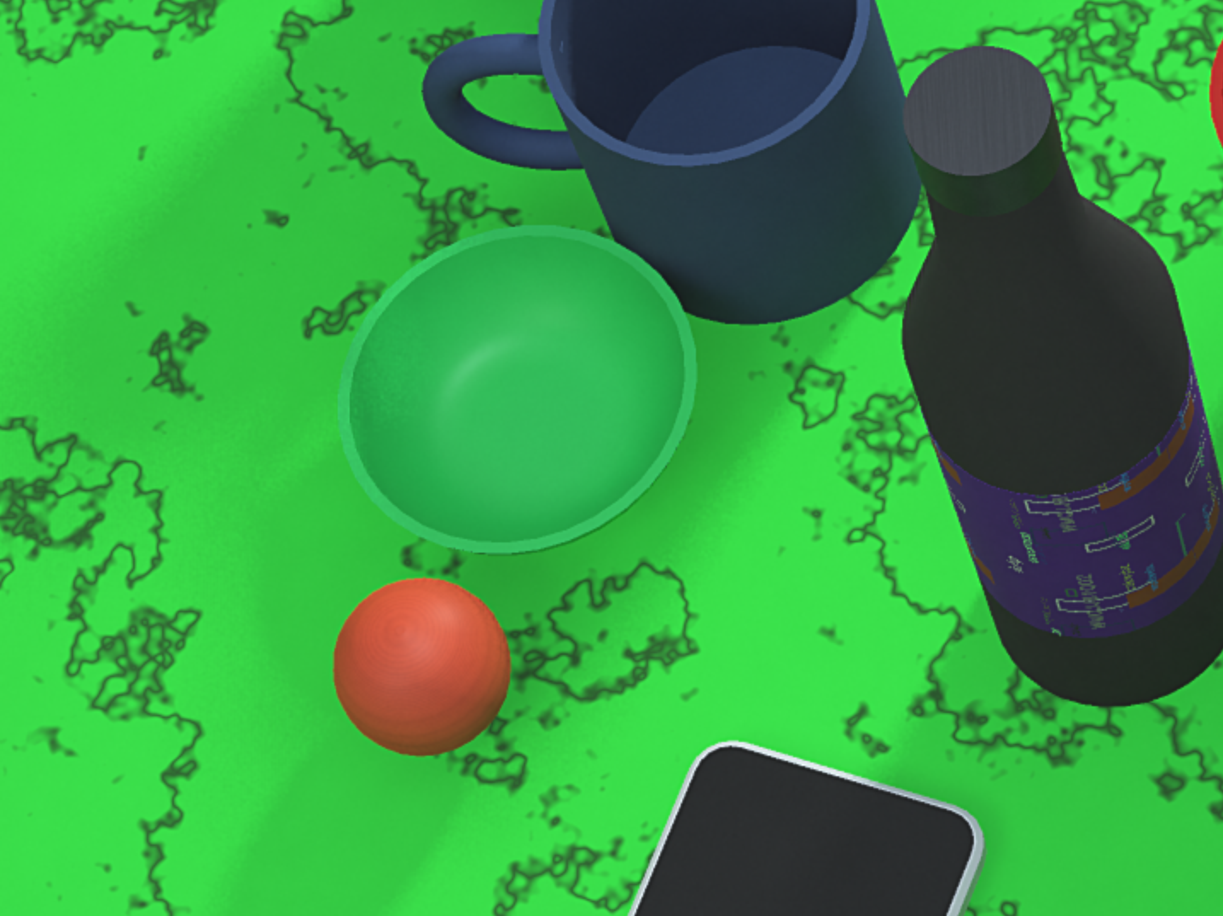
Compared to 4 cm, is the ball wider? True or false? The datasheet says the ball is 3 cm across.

false

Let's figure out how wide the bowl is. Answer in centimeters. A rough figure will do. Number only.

6

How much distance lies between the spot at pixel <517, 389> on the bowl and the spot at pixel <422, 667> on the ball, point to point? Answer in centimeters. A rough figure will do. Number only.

7

